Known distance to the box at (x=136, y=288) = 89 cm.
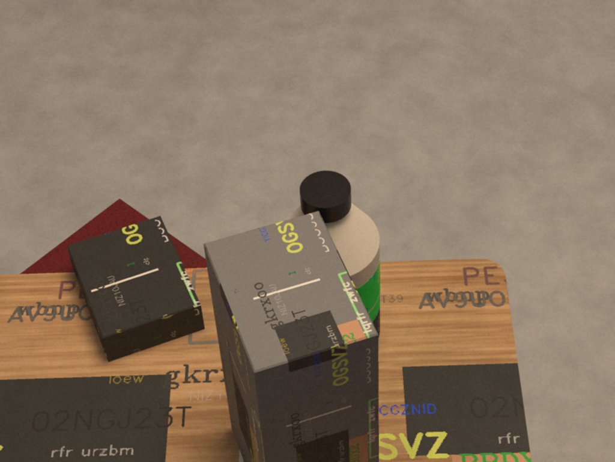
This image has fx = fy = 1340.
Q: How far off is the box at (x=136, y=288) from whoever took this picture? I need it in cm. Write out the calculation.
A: Distance from the camera = 89.0 cm (given)
No estimate is needed, so the answer is 89.0 cm.
